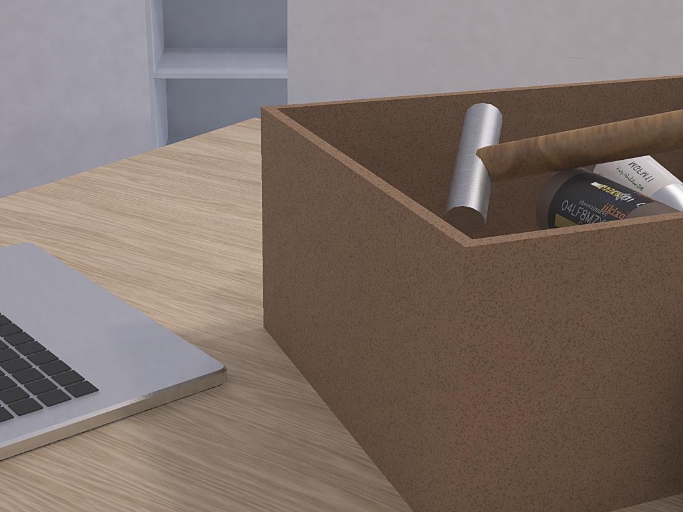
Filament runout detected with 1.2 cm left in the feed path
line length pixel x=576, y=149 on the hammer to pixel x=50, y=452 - 37.9 cm
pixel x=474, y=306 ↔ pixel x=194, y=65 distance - 162.6 cm
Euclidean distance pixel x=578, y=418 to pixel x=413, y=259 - 12.1 cm
